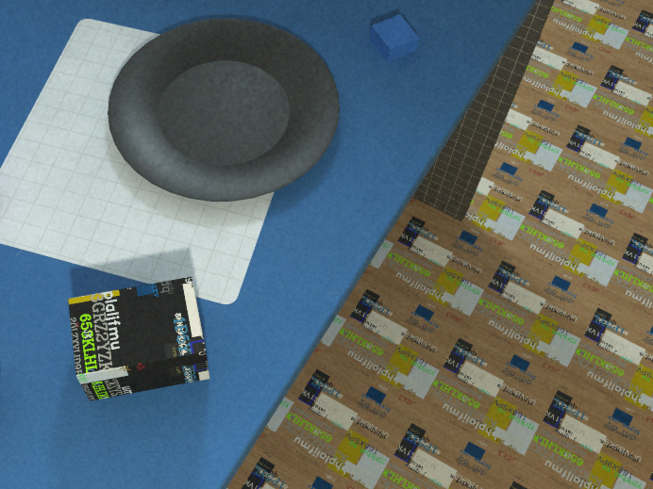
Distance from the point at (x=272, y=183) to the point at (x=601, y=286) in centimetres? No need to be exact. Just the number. 89
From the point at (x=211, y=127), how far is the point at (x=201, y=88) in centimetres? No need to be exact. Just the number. 6
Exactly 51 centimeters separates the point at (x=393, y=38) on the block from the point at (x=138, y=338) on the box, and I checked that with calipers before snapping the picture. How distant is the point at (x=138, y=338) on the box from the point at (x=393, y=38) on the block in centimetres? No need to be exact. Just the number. 51
